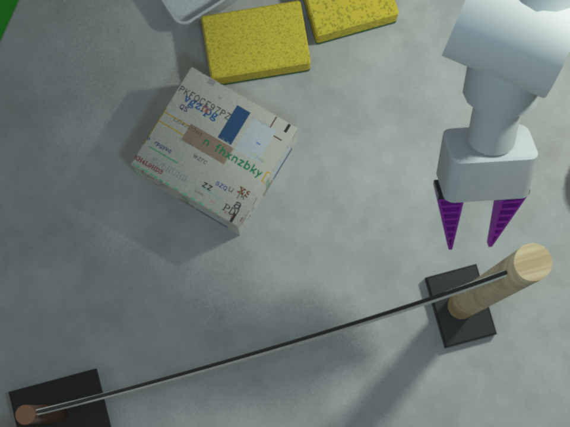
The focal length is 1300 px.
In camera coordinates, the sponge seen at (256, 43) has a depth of 1.45m.
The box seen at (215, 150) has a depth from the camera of 1.4m.
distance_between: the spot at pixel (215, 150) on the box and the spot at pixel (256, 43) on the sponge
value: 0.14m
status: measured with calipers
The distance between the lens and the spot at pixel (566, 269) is 1.45m.
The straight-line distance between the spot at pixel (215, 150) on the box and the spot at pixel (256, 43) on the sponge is 0.14m.
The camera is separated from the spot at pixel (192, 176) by 1.4m.
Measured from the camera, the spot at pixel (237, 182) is 1.4m away.
